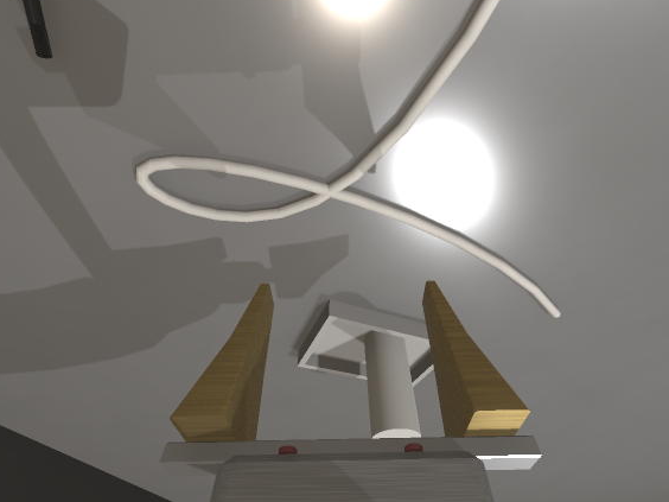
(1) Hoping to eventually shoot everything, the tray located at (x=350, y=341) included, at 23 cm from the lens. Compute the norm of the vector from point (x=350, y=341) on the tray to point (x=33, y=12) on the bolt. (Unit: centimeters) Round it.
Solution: 24
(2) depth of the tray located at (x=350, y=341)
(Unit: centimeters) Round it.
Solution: 27
